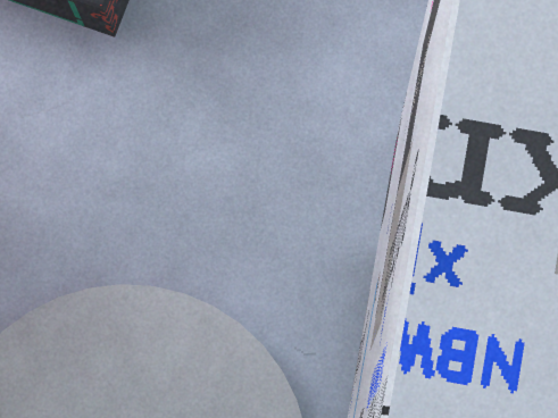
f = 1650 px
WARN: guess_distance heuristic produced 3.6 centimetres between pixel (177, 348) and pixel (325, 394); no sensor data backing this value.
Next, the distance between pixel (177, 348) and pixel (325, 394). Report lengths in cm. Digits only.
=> 4.3
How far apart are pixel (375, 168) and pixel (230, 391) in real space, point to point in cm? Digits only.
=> 7.6
